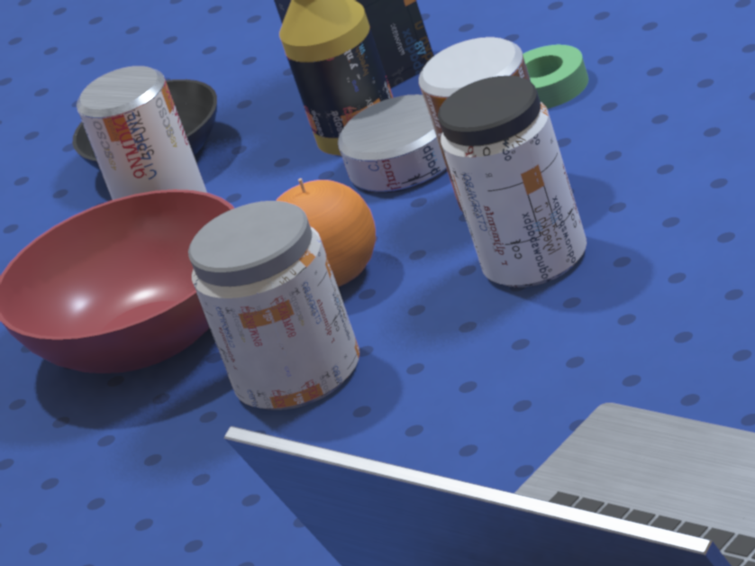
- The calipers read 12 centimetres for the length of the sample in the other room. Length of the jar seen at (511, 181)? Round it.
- Around 14 centimetres
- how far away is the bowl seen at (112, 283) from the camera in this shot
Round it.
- Around 229 centimetres
